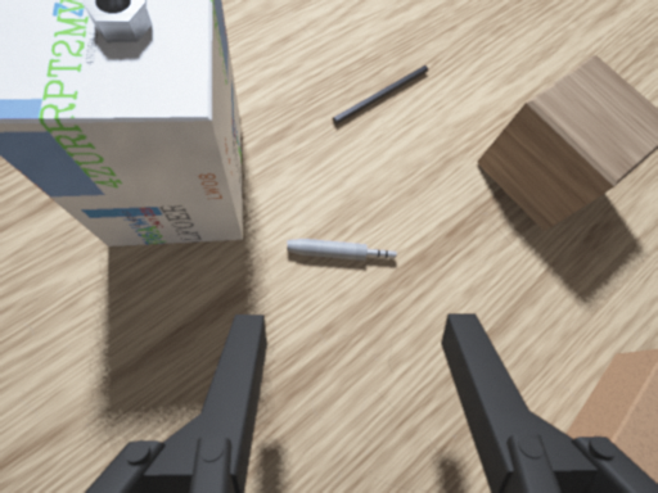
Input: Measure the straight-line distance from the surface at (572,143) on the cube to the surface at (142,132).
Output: 15.2 cm
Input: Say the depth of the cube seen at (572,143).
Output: 15.5 cm
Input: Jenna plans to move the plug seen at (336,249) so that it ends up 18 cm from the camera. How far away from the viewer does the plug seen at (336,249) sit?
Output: 17.1 cm
